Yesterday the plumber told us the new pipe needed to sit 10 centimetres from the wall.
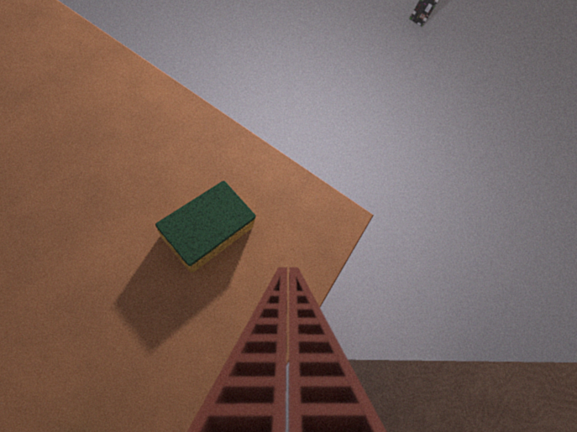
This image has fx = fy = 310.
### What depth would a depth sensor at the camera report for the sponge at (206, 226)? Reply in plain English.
Roughly 33 centimetres from the viewpoint.

